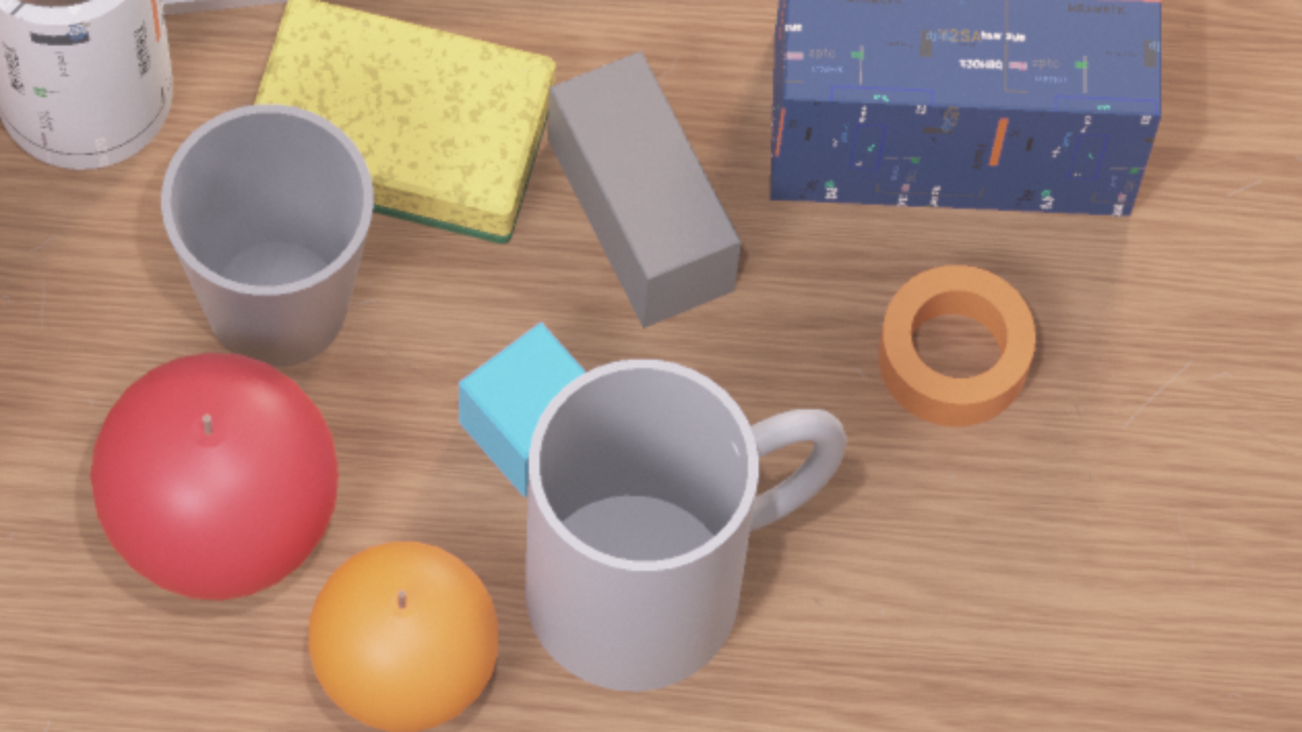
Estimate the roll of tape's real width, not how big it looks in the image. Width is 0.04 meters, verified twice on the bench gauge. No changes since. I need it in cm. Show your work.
Real span ≈ 4.0 cm (from the question)
No estimate is needed, so the answer is 4.0 cm.
